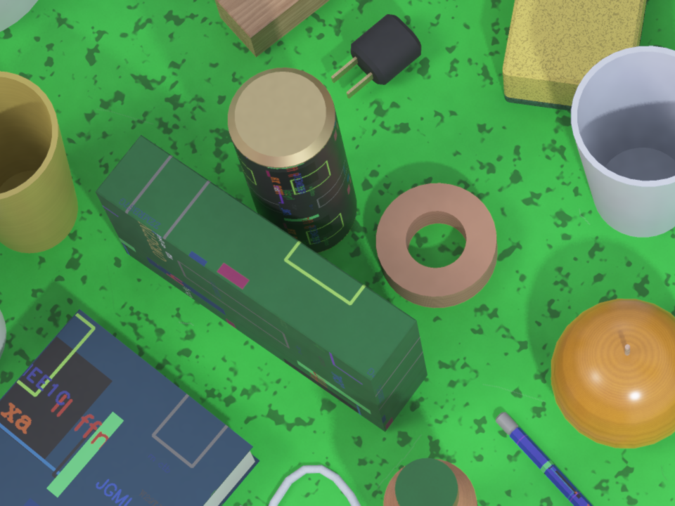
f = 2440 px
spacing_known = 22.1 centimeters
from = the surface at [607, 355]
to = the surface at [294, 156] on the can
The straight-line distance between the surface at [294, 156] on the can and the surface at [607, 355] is 22.1 centimeters.
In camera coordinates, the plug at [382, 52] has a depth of 159.3 centimeters.
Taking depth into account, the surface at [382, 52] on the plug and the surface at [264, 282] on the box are 21.5 centimeters apart.
